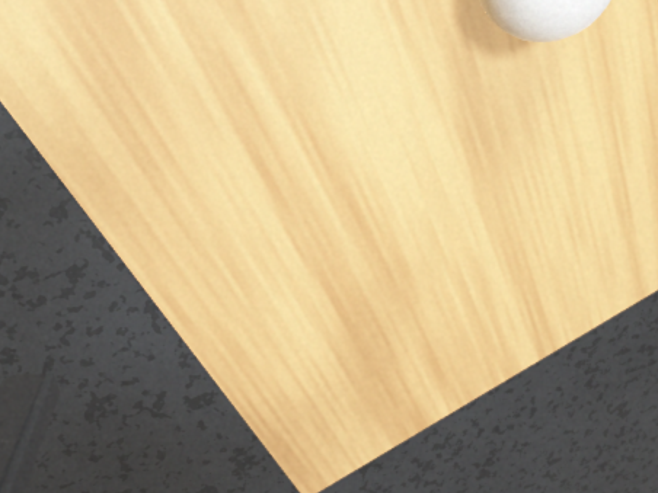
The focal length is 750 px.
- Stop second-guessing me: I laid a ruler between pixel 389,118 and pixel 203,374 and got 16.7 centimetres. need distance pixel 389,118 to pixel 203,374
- 16.7 centimetres
